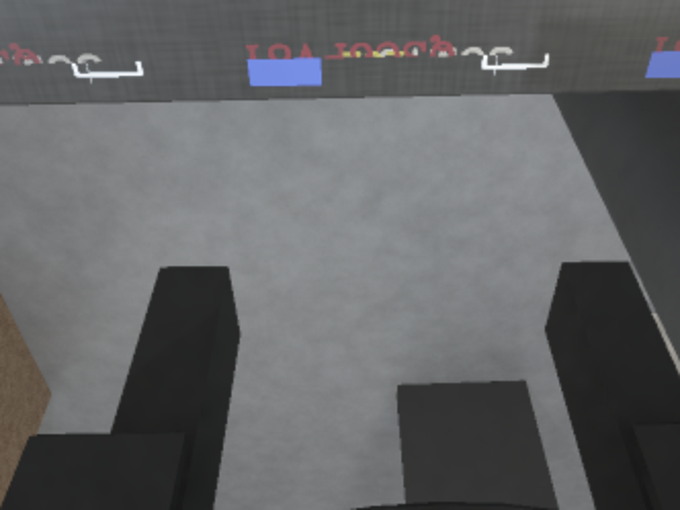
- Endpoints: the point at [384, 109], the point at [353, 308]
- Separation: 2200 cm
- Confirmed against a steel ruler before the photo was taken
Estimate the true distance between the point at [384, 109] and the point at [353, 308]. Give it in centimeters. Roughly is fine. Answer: I think there's been a mix-up: it looks like 56 cm, not 2200 cm.
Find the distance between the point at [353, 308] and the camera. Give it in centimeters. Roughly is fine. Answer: I'd estimate 168 cm.
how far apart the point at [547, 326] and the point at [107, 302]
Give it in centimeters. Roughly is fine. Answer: It comes to 162 cm.
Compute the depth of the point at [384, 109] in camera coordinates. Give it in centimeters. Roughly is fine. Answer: Maybe 131 cm.
